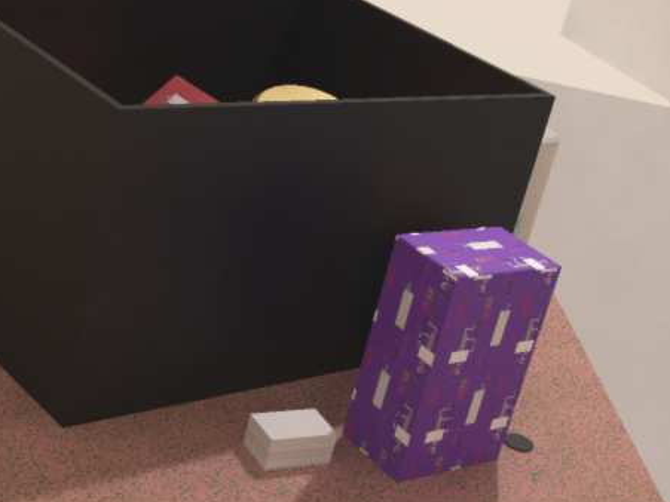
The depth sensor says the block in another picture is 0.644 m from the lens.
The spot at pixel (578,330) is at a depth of 3.584 m.
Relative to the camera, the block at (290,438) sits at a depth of 0.917 m.
